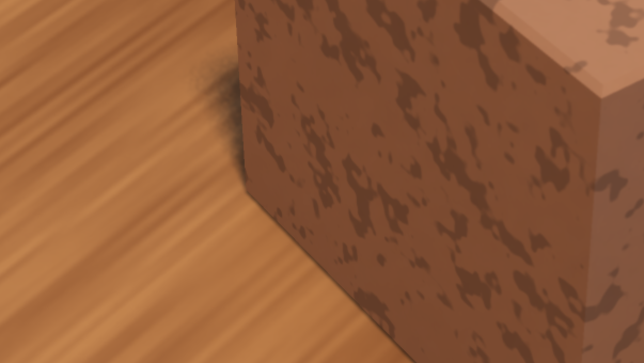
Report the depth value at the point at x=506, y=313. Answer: Close to 24 centimetres.
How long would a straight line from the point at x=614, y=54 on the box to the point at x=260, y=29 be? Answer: I get 7 centimetres.
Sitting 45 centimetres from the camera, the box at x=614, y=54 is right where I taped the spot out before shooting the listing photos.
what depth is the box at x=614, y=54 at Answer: That's 45 centimetres.
